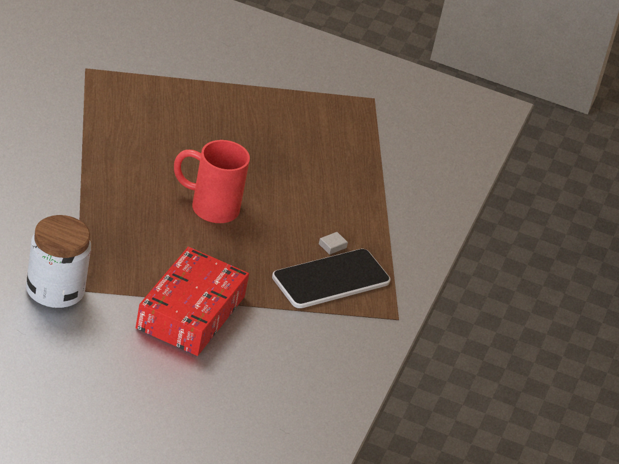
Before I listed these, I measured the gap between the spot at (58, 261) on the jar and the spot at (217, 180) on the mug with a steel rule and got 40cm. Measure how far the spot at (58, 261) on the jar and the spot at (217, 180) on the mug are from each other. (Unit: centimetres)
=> 40
